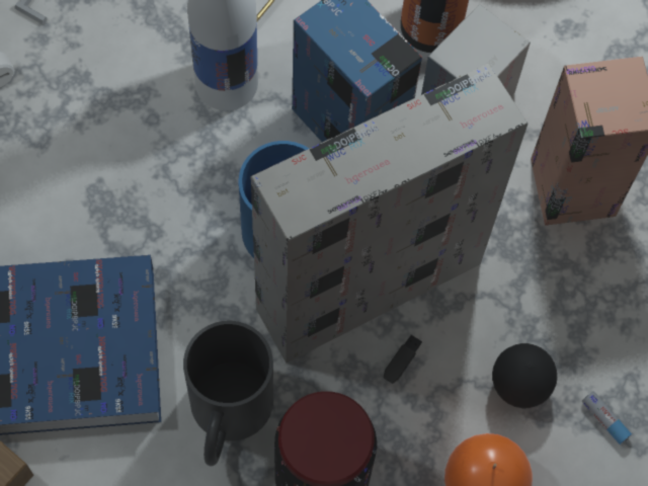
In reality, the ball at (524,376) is 54 millimeters wide.
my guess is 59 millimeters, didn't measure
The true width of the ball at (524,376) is 54 millimeters.
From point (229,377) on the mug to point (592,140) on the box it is 375 millimeters.
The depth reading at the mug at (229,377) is 1337 millimeters.
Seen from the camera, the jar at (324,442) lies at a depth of 1185 millimeters.
